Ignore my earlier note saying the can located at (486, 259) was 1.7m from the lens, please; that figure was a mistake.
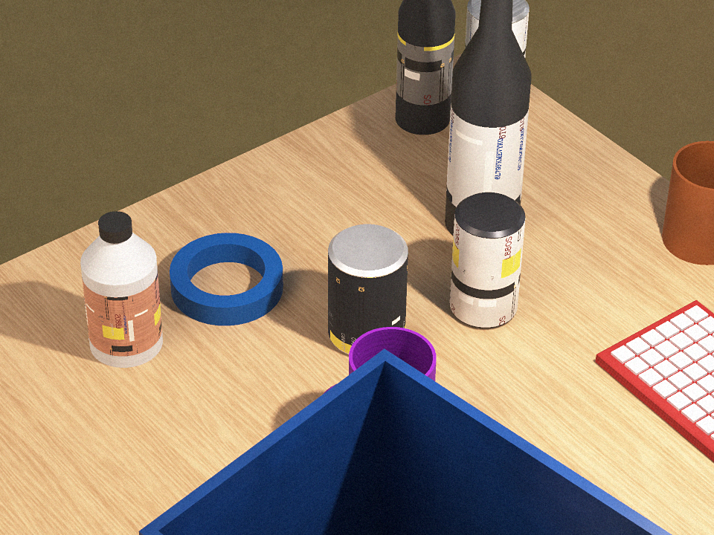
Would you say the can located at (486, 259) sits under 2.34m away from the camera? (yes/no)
yes
